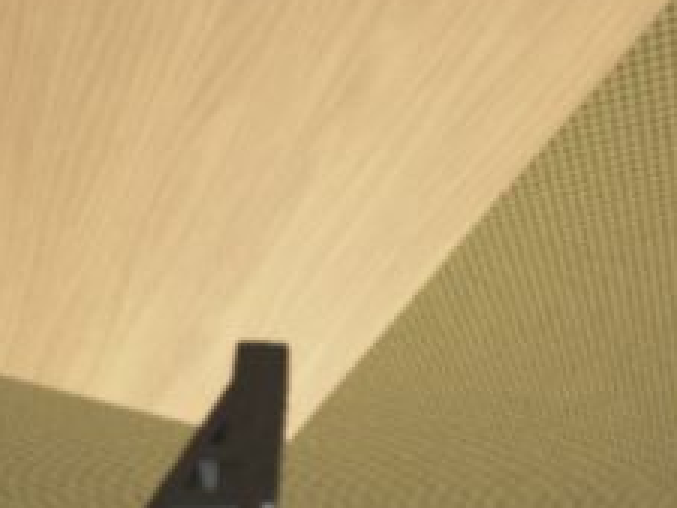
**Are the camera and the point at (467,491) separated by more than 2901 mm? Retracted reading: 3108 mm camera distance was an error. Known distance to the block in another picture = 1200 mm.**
no

